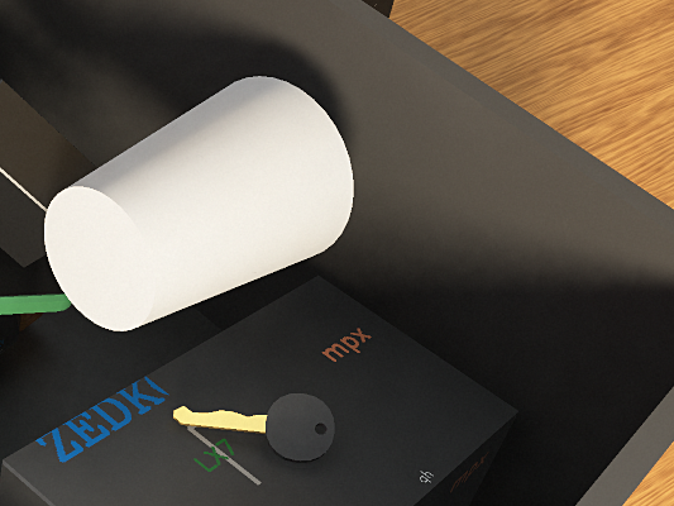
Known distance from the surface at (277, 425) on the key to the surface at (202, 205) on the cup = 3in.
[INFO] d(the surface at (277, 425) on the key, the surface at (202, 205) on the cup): 3in
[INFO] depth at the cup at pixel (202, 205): 12.6in
